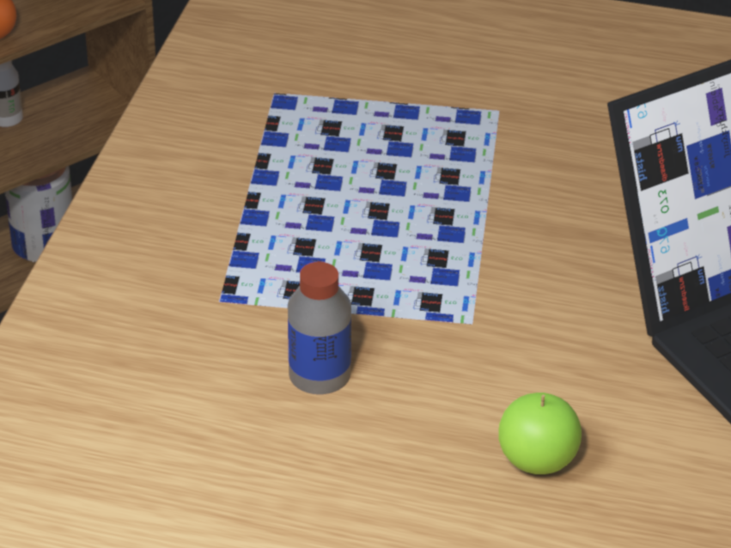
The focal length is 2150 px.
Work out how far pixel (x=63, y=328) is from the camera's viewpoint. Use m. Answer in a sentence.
Pixel (x=63, y=328) sits about 1.75 m away.

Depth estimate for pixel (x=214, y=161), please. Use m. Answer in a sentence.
I'd estimate 1.92 m.

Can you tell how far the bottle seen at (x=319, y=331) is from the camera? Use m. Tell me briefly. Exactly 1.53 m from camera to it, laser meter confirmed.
Depth: 1.53 m.

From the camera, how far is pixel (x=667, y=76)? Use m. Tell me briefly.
1.88 m from the camera.

